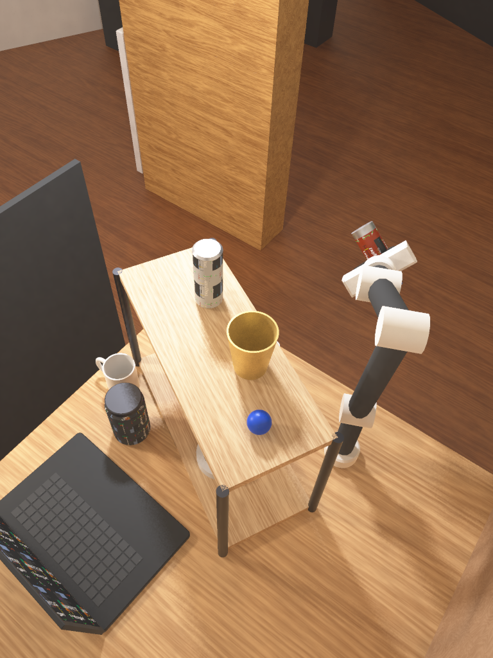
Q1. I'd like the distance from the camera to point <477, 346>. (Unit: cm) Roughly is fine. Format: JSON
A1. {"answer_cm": 217}

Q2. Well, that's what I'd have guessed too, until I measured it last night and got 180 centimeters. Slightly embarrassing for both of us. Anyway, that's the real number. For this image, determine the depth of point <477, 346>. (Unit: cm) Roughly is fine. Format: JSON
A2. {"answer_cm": 180}

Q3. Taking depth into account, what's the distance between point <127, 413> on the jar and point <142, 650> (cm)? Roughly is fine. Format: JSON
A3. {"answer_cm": 35}

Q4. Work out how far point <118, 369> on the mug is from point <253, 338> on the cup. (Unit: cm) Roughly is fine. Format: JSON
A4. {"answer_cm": 40}

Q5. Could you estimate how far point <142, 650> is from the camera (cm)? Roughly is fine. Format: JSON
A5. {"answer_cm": 80}

